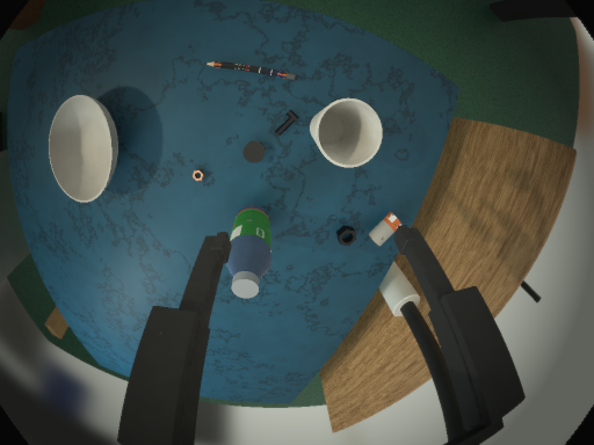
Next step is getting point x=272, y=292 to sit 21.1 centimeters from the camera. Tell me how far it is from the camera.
44.9 centimeters

